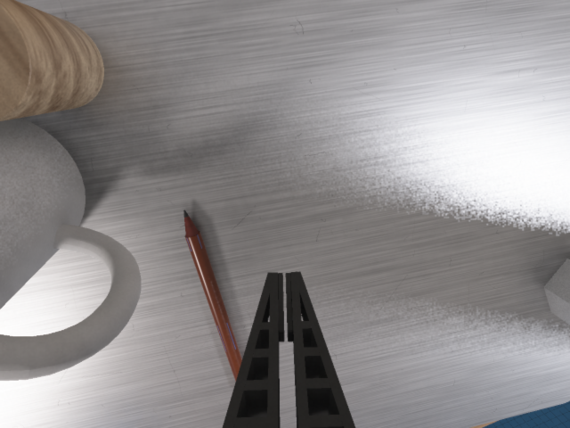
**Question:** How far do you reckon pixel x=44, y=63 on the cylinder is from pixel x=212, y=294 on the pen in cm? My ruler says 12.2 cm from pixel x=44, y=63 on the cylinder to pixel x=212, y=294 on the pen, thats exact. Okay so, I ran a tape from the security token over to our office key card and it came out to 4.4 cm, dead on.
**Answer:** 12.2cm

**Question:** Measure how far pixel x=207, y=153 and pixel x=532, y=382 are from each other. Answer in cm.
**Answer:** 27cm

